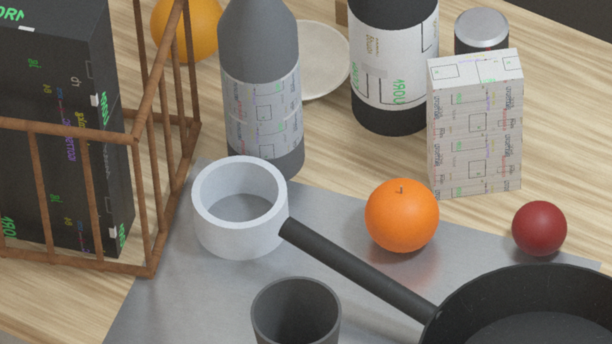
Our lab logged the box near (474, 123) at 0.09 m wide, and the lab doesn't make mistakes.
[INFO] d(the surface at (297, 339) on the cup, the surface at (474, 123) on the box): 0.27 m
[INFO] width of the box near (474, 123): 0.09 m
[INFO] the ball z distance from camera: 2.81 m
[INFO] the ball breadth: 0.05 m
